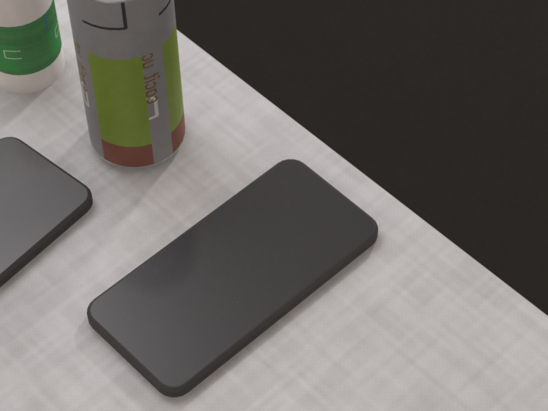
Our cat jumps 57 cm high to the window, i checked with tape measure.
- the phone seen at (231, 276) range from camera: 77.6 cm
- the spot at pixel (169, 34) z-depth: 76.6 cm
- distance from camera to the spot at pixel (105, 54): 75.7 cm
